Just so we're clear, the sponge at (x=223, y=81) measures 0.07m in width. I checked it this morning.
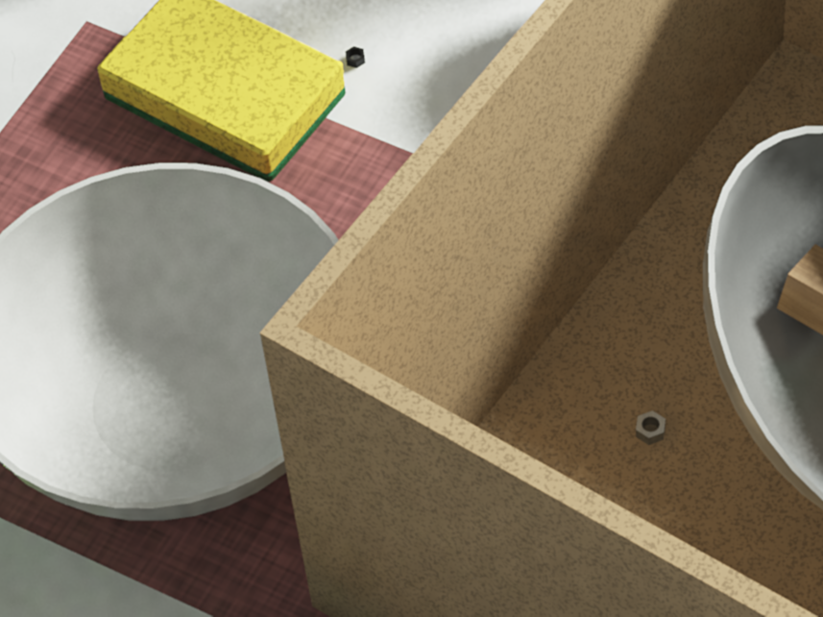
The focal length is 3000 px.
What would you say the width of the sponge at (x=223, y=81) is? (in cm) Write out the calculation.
Physical size = 7.0 cm, as given
There's nothing to calculate: the width is 7.0 cm.
